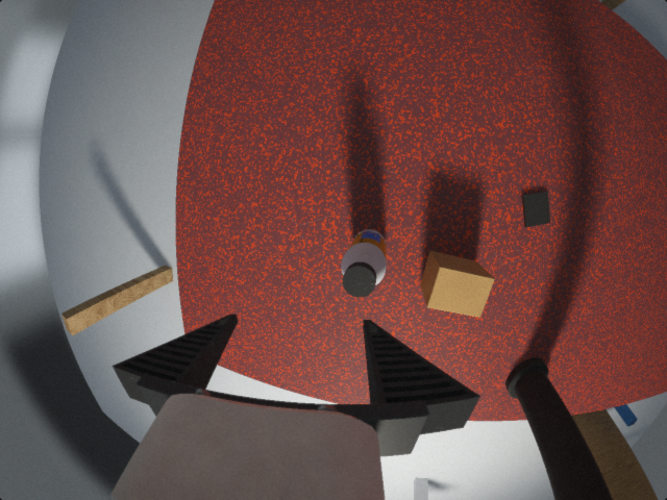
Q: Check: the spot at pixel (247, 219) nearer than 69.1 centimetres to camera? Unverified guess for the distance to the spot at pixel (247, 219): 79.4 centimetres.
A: yes
